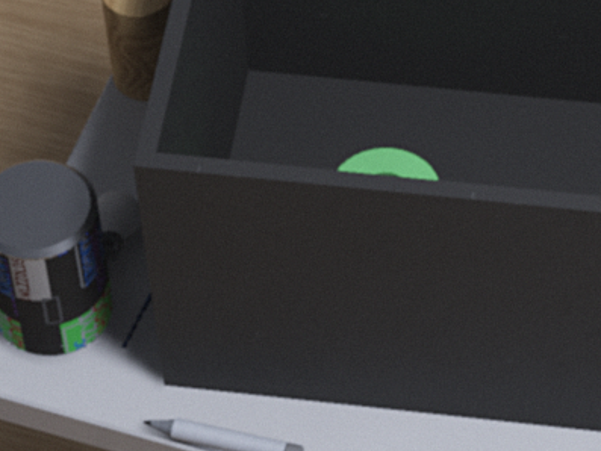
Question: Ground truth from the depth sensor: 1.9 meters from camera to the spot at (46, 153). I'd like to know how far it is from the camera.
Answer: 1.9 meters

